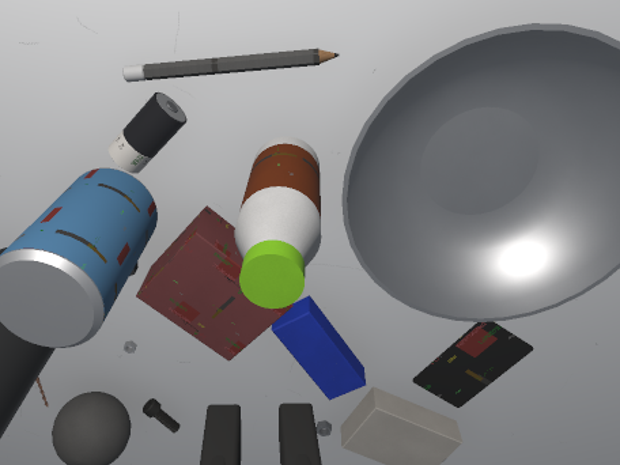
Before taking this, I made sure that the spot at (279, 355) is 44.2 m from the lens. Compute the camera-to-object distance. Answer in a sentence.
It looks closer to 44.2 cm, so I'd double-check that 44.2 m.
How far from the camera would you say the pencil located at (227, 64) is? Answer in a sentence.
I'd estimate 32.1 cm.
